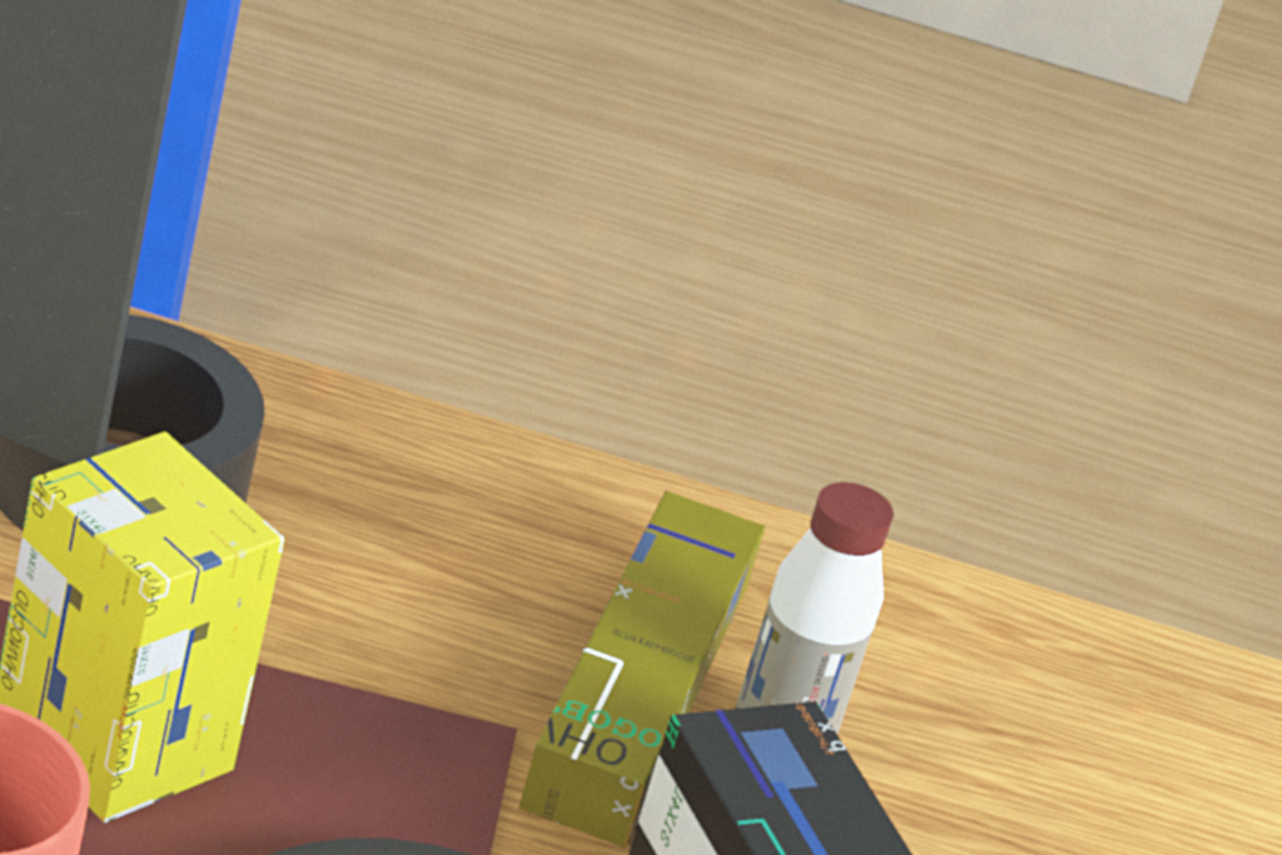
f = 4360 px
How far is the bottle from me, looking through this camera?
6 ft.
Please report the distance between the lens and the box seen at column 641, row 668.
6 ft.
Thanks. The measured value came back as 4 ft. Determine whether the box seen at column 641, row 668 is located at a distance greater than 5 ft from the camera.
No.
